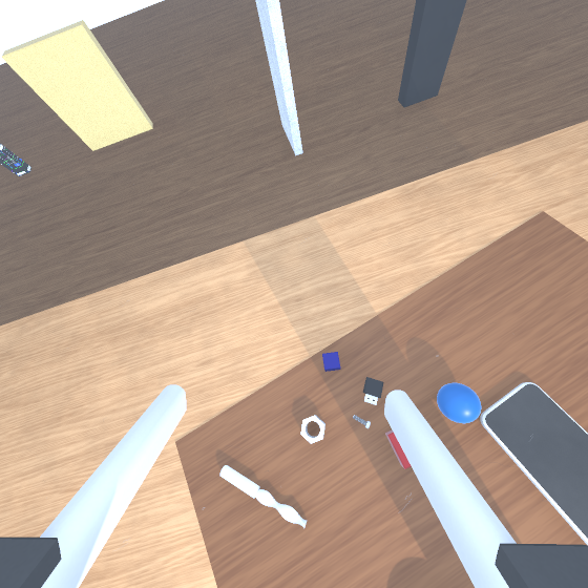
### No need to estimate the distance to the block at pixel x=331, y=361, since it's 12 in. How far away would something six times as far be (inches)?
72

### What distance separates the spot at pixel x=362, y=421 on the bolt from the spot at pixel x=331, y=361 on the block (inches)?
2.9

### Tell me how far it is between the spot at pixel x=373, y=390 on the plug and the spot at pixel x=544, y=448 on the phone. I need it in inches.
6.5

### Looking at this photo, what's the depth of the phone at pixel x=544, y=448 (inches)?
9.8

